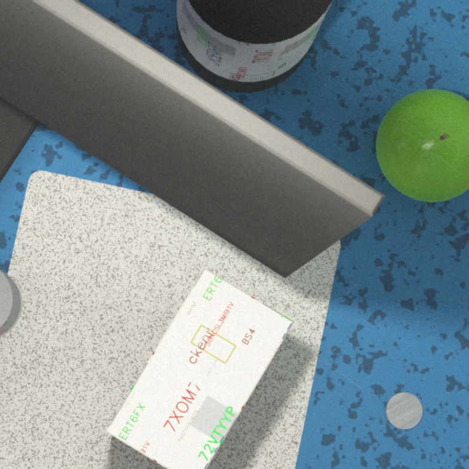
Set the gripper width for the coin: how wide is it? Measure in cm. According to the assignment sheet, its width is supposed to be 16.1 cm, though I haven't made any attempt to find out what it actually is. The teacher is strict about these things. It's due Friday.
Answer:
2.3
